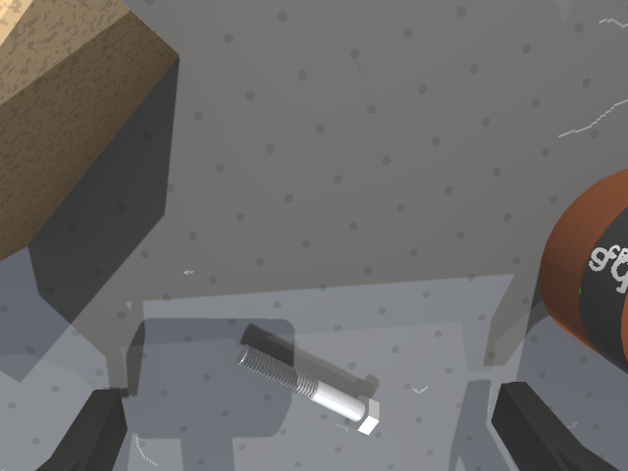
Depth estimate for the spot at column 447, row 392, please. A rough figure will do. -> 13 centimetres
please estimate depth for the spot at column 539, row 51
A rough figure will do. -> 11 centimetres
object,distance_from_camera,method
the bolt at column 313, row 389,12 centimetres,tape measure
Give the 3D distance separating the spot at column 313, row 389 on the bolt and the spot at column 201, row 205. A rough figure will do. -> 6 centimetres
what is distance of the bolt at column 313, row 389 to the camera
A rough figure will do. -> 12 centimetres
